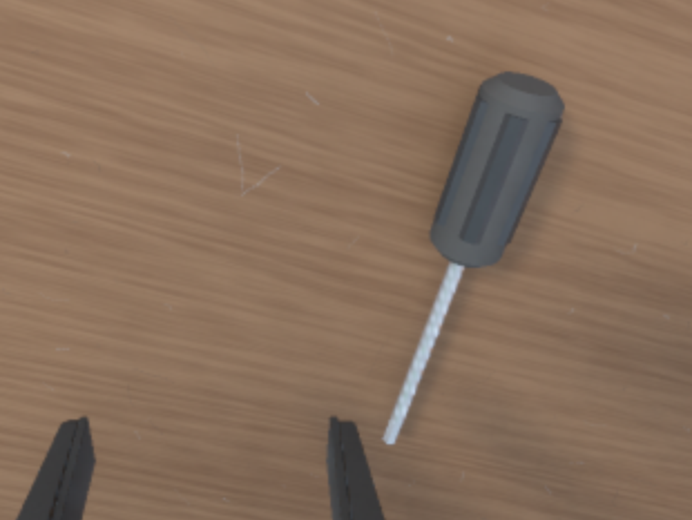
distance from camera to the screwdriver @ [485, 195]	17.8 centimeters.
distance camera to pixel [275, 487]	27.3 centimeters.
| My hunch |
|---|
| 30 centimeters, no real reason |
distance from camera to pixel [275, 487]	27.3 centimeters.
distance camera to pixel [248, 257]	20.7 centimeters.
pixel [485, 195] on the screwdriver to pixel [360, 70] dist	4.4 centimeters.
